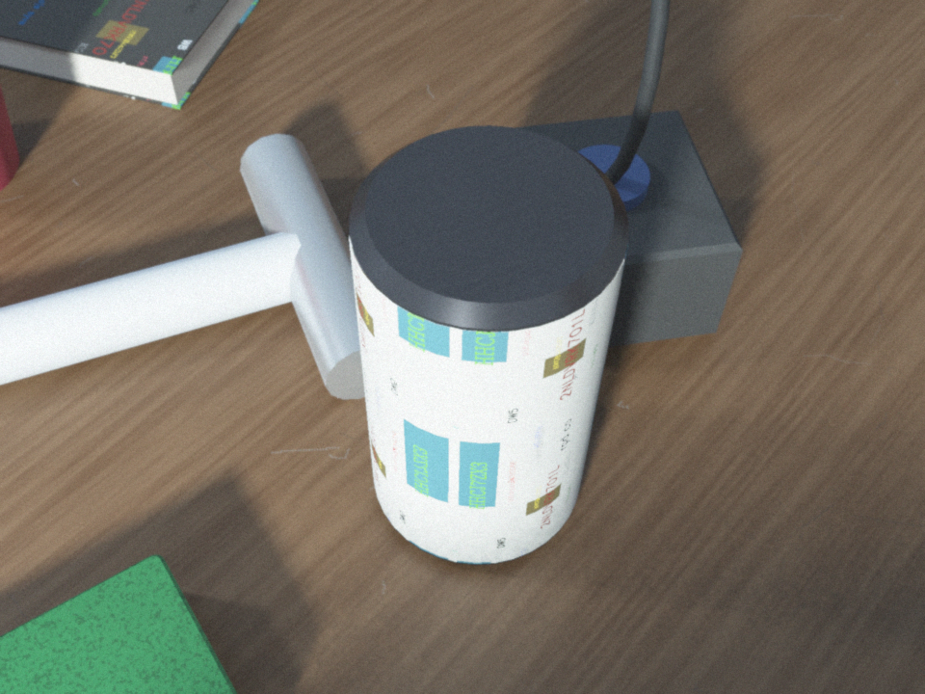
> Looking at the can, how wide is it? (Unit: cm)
6.3
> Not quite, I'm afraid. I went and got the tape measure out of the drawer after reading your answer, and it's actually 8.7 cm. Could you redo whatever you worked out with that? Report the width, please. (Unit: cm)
8.7
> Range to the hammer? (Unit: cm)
50.1
